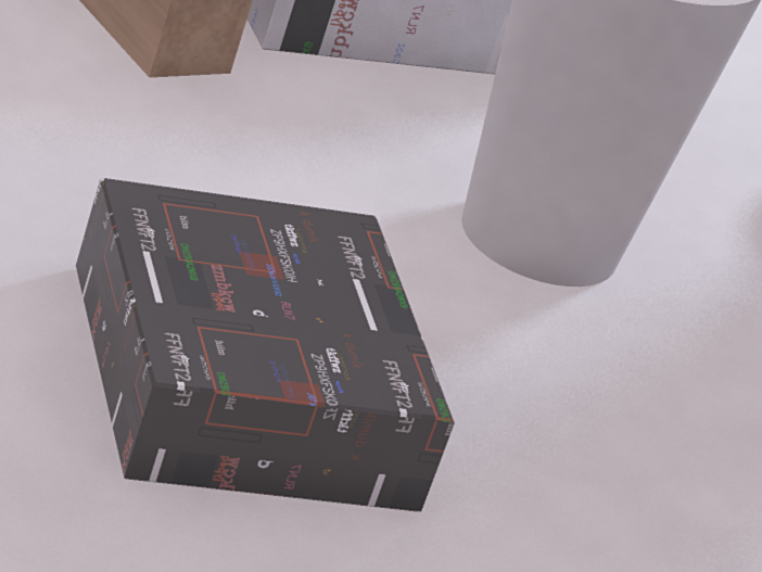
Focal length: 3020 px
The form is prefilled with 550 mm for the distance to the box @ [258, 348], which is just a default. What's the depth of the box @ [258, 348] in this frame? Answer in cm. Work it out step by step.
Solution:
Actual size ≈ 8.7 cm
Edge pixels: (89, 325), (430, 364)
Size in pixels = √((430 − 89)² + (364 − 325)²) = 343 px
Depth = focal length × actual size ÷ size in pixels = 3020 × 8.7 ÷ 343 = 76.6 cm
